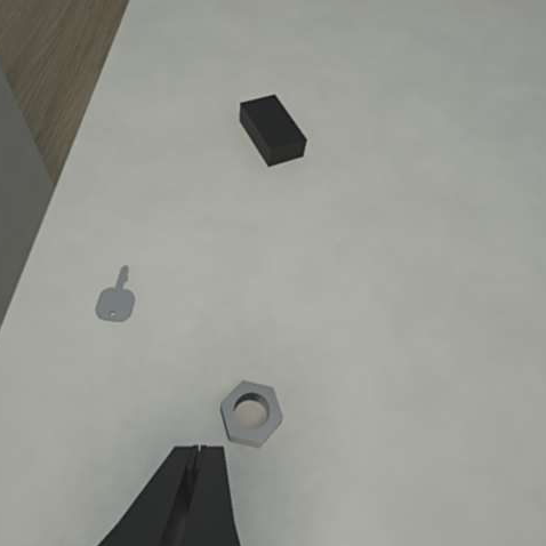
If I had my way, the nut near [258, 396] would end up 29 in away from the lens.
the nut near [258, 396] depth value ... 13 in.
